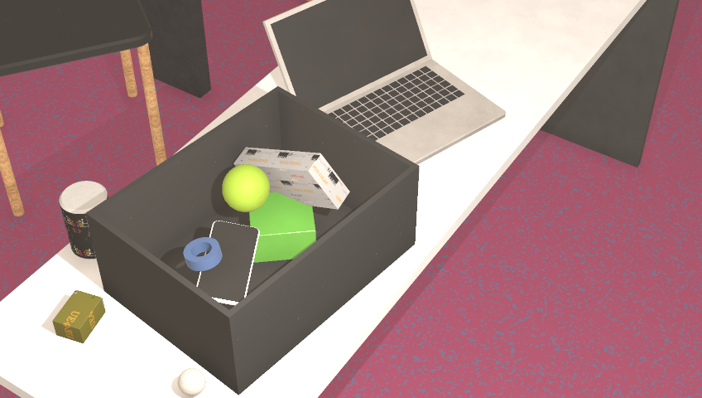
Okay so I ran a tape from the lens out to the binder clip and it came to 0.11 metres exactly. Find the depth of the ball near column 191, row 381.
Maybe 1.52 metres.
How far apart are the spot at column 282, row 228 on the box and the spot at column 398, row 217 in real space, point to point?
The distance is about 0.18 metres.
